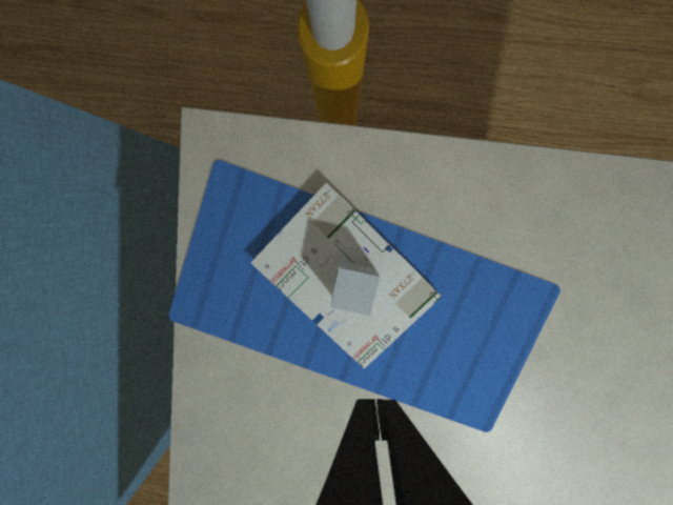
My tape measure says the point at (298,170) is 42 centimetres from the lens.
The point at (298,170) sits 42 centimetres from the camera.
